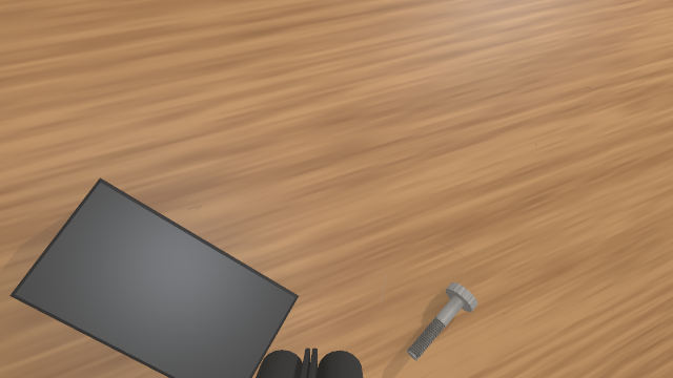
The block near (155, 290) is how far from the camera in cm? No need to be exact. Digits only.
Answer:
14
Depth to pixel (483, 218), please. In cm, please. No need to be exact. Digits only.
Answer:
21
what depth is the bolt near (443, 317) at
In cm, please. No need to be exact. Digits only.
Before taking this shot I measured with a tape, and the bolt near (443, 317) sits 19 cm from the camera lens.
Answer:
19
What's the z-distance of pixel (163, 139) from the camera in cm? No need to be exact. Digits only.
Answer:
17
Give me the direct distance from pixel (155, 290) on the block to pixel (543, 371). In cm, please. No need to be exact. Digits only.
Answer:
18
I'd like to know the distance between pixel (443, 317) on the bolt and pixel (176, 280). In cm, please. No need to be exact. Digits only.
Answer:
11
